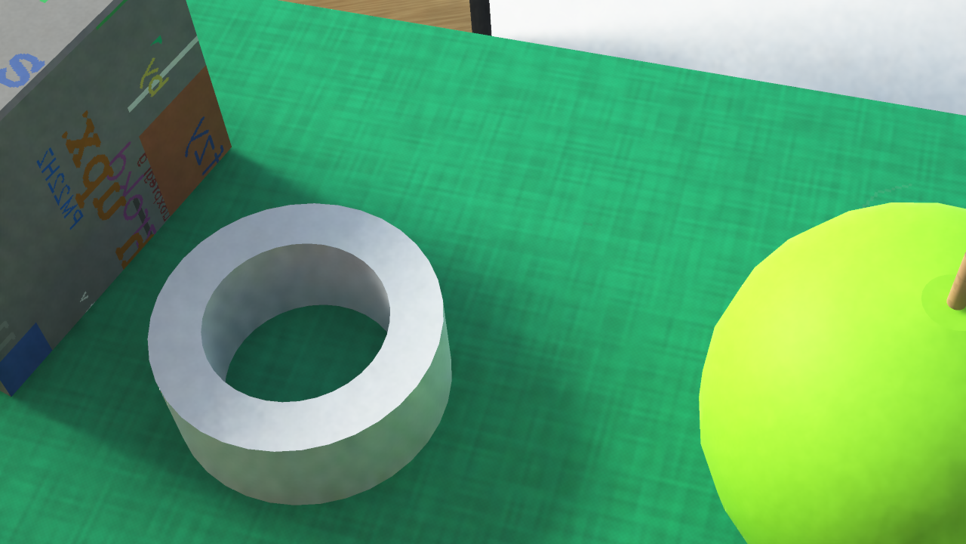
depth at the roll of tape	243 millimeters
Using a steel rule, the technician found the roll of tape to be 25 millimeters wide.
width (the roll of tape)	25 millimeters
